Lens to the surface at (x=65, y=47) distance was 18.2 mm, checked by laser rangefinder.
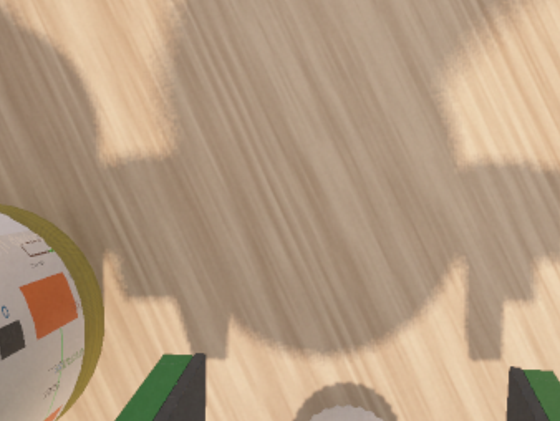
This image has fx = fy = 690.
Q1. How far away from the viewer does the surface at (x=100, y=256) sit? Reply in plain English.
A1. 18.3 cm from the camera.

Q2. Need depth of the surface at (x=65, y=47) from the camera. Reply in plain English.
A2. About 18.2 cm, going by the photo. Is 18.2 mm a typo?

